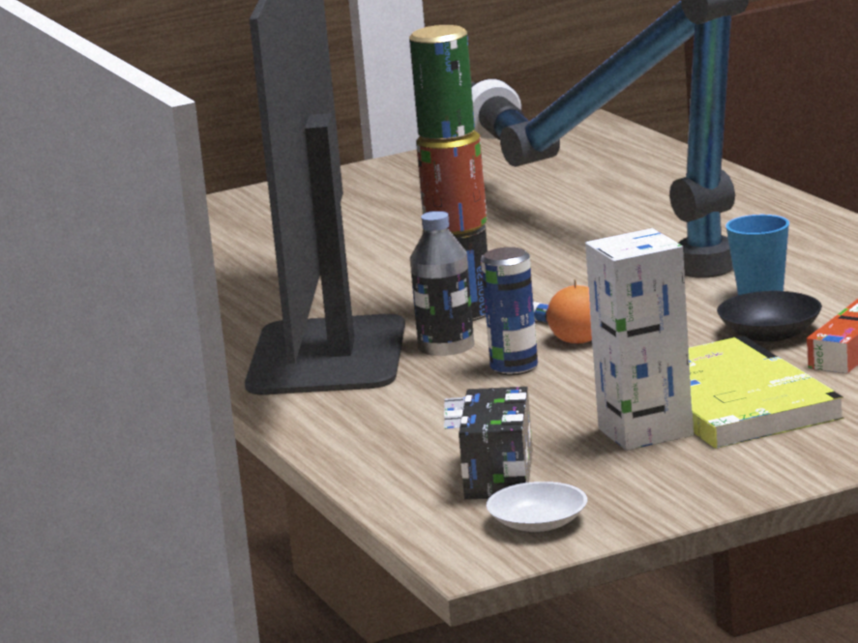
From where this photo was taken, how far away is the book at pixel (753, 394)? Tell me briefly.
Depth: 2.63 metres.

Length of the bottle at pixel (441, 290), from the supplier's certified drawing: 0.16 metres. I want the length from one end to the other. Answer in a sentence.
It's 0.16 metres long.

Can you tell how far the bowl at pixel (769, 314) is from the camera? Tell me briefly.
2.8 metres from the camera.

